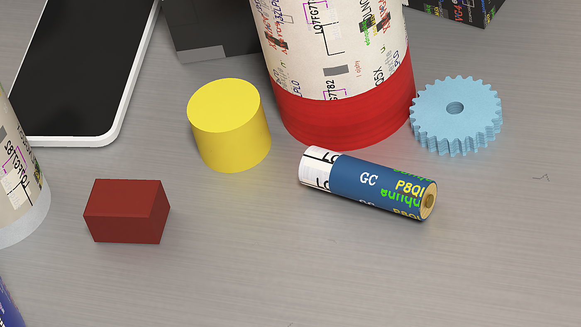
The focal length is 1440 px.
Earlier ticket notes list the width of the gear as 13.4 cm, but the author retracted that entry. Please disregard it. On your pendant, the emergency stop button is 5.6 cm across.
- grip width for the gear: 4.8 cm
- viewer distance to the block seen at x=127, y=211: 73.6 cm
